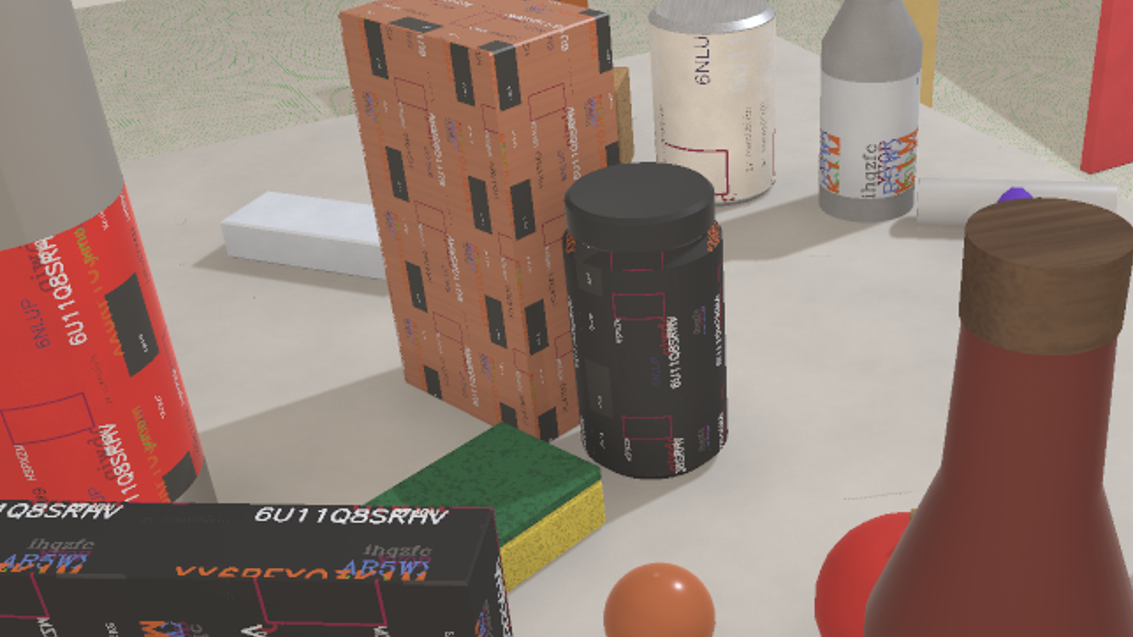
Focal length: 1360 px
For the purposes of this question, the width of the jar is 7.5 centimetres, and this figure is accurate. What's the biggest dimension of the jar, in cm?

15.8

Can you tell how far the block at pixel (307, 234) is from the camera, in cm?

90.7

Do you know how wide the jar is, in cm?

7.5

